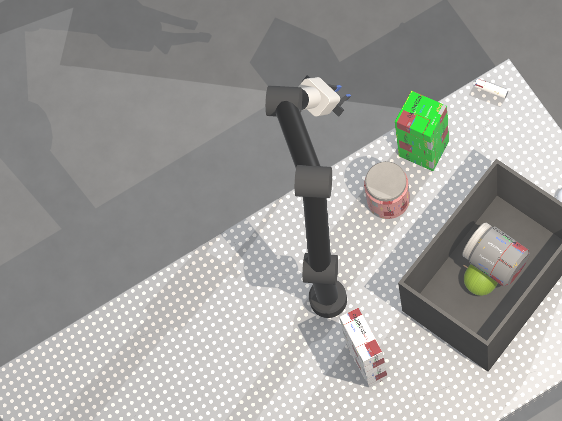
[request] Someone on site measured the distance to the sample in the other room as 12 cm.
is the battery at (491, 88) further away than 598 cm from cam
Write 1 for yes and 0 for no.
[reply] 0
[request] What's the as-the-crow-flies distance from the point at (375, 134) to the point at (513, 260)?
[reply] 110 cm
